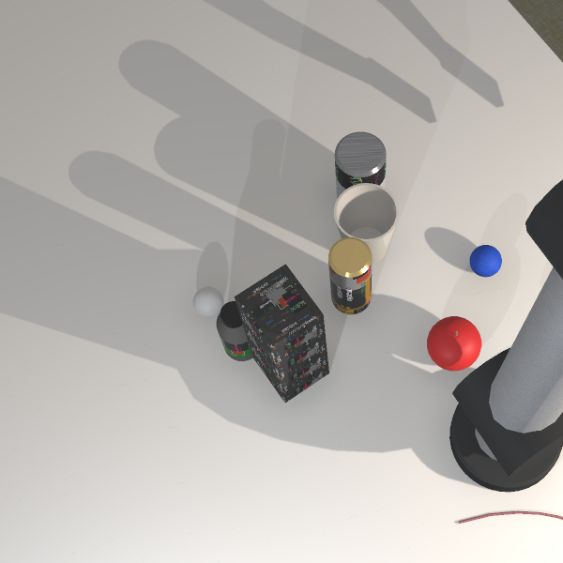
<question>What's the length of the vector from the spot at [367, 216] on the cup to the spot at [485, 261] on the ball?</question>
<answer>About 0.17 meters</answer>
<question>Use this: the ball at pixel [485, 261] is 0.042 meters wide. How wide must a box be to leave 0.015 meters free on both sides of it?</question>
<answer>0.072 meters</answer>
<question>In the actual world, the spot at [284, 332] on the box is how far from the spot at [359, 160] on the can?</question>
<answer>About 0.295 meters</answer>
